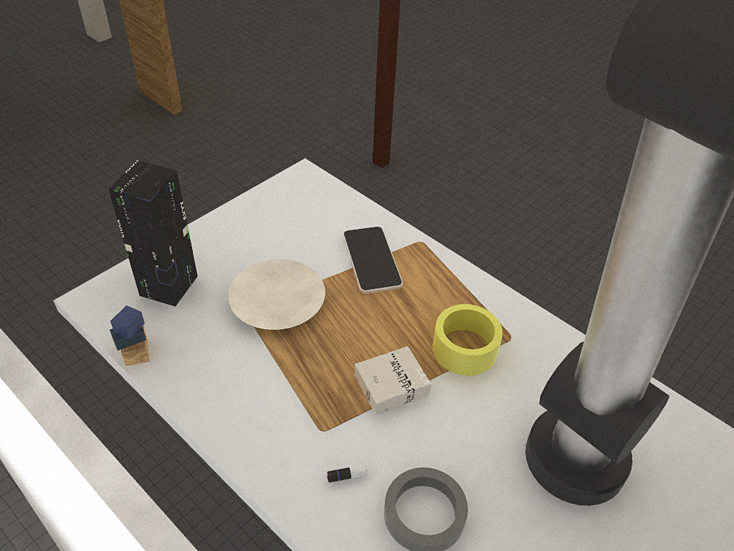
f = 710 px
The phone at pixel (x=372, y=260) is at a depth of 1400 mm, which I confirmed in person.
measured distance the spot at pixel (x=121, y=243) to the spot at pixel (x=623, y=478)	2111 mm.
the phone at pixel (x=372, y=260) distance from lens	1400 mm.
